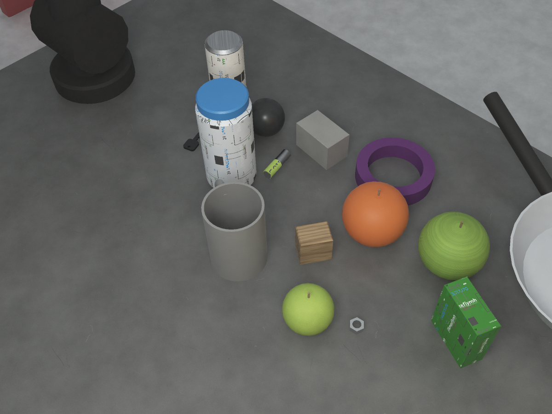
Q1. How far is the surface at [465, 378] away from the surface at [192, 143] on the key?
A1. 49.4 cm

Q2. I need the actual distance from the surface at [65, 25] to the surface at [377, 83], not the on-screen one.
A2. 48.2 cm

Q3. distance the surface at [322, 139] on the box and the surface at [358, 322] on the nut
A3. 26.4 cm

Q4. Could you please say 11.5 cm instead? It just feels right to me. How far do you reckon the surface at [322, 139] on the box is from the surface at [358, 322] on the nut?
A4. 26.4 cm

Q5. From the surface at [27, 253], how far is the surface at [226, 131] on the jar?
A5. 30.7 cm

